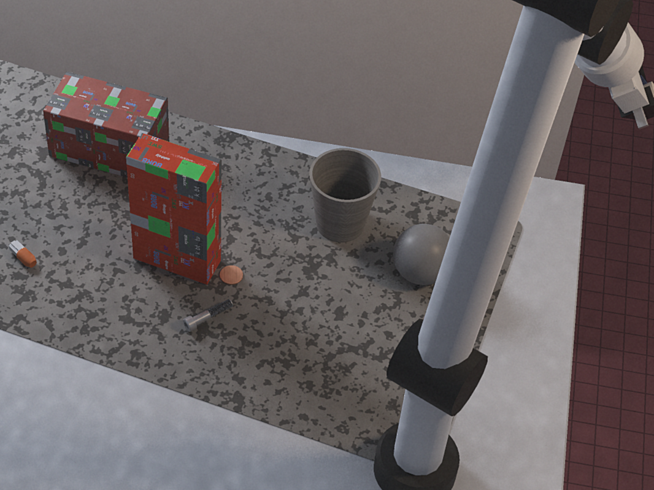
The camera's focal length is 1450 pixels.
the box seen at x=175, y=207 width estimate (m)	0.1
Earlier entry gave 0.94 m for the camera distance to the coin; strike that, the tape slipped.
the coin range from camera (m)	1.59
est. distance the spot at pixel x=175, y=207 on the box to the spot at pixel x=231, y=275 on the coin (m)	0.13
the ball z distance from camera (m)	1.54
